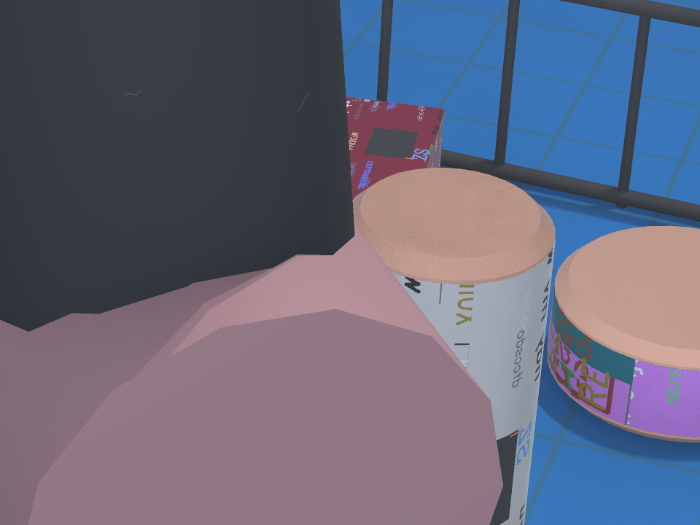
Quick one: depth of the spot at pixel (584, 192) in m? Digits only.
0.824
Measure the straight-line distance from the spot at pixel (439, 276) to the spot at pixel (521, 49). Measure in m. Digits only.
0.431
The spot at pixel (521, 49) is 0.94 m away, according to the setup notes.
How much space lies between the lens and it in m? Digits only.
0.94
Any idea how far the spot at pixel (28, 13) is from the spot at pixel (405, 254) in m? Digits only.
0.203
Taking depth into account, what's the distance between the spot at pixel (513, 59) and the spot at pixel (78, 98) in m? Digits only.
0.484
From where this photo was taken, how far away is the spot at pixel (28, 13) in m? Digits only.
0.336
